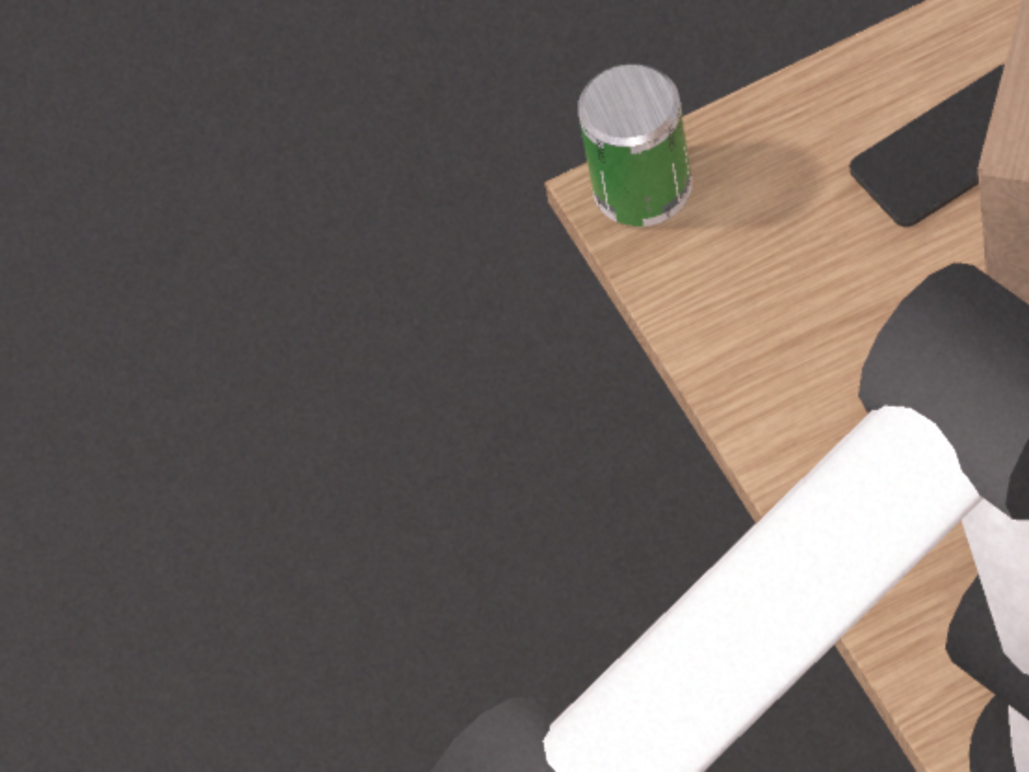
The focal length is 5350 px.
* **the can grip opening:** 0.07 metres
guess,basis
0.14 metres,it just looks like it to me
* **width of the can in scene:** 0.07 metres
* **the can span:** 0.12 metres
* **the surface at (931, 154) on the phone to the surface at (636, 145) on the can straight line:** 0.24 metres
